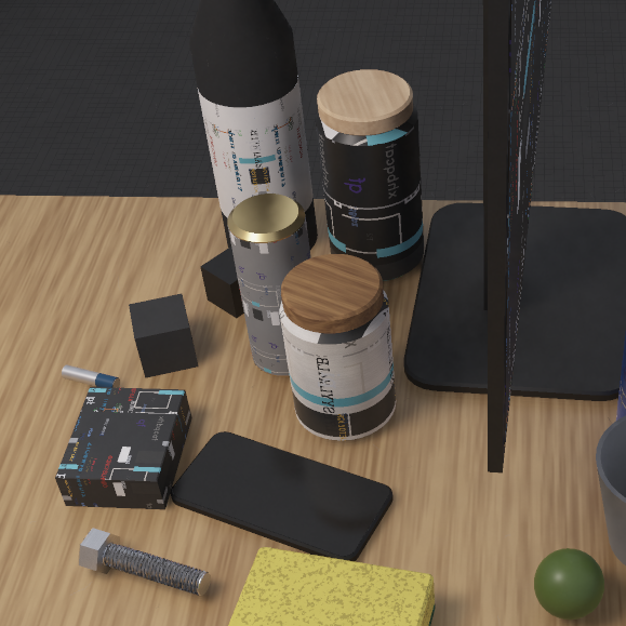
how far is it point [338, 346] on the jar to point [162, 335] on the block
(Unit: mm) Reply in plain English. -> approx 169 mm
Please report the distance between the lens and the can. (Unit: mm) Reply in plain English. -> The depth is 827 mm.
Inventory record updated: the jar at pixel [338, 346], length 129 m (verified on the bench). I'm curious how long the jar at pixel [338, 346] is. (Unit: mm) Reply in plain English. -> It looks closer to 129 mm, so I'd double-check that 129 m.
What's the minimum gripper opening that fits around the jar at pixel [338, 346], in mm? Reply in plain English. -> That'd be about 69 mm.
